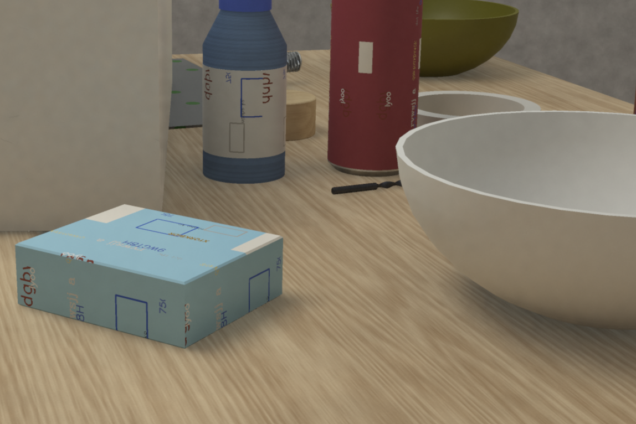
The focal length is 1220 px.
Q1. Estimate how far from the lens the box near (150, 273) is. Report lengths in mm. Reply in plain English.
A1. Estimated at 466 mm.

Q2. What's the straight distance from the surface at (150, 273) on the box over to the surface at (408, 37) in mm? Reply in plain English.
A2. Estimated: 287 mm.

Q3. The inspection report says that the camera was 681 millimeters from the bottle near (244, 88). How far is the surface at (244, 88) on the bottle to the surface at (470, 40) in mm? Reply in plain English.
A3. 364 mm

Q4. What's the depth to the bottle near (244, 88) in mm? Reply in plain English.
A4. 681 mm, going by the figure you gave.

